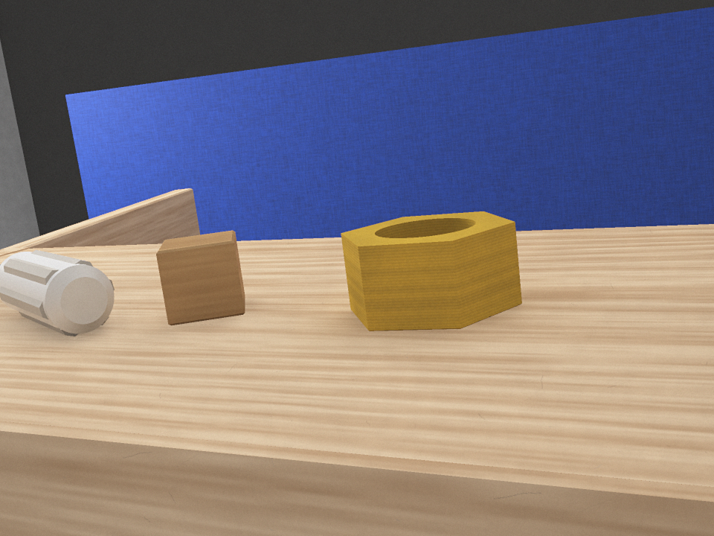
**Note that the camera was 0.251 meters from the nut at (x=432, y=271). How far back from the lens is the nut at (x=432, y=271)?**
0.251 meters.

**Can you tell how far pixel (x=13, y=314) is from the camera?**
About 0.353 meters.

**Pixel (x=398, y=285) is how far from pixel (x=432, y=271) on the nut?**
About 0.012 meters.

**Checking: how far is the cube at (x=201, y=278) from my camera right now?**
About 0.298 meters.

